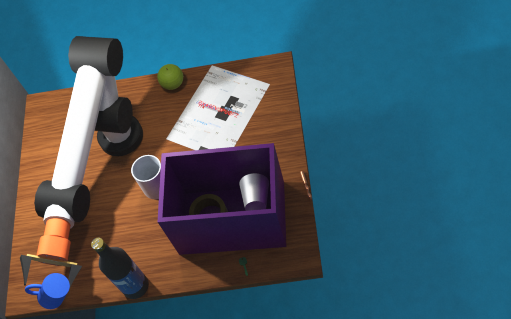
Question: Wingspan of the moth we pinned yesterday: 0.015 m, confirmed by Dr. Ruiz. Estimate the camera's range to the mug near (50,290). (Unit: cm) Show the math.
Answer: Real size ~ 9.5 cm
Opposite edges: (37, 299), (69, 282)
Apparent size = sqrt((69 - 37)**2 + (299 - 282)**2) = 36 px
Focal length ~ 710 px
Depth = focal length * real size / apparent size = 710 * 9.5 / 36 = 187.4 cm
